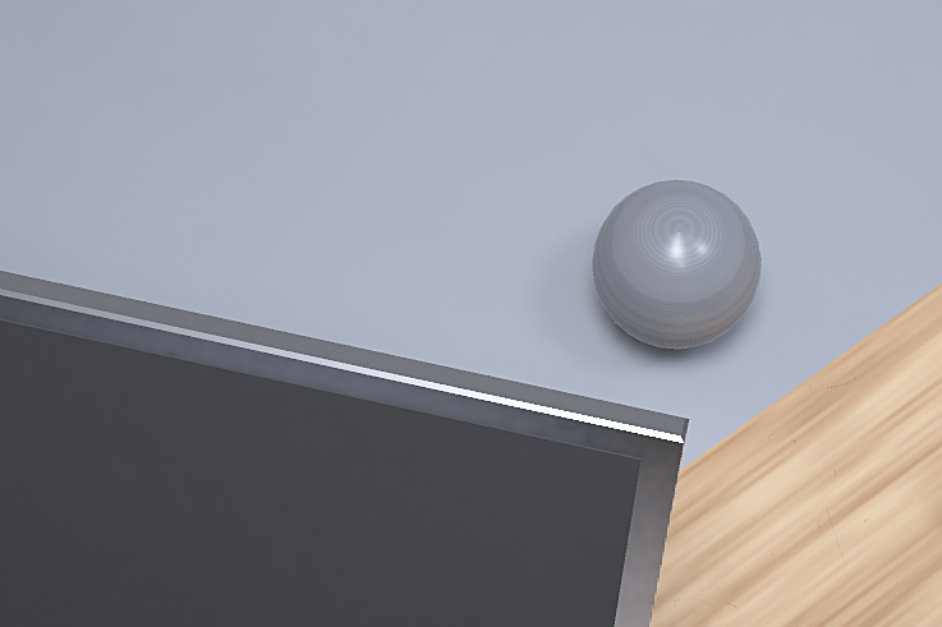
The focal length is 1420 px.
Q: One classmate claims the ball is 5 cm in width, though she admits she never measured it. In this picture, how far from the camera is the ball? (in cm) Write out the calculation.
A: Real size ≈ 5.8 cm
Endpoints: (597, 238), (755, 290)
Size in pixels = sqrt((755 - 597)^2 + (290 - 238)^2) = 166 px
Distance = focal length * real size / size in pixels = 1420 * 5.8 / 166 = 49.6 cm
